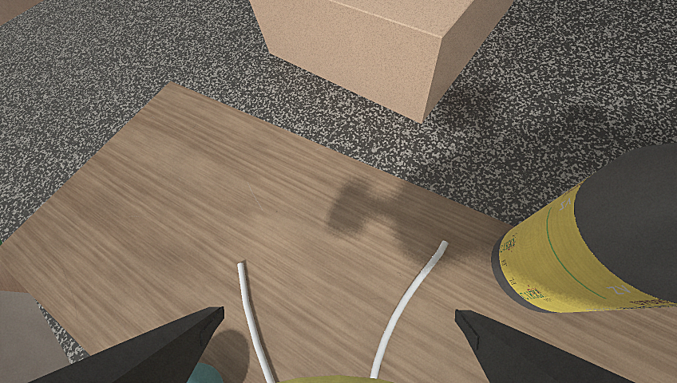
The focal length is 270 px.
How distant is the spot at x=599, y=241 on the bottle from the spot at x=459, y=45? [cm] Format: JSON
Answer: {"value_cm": 18.7}
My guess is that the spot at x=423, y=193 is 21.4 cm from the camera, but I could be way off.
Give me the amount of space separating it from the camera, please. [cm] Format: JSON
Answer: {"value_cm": 23.2}
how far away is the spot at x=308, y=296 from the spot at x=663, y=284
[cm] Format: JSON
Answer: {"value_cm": 18.2}
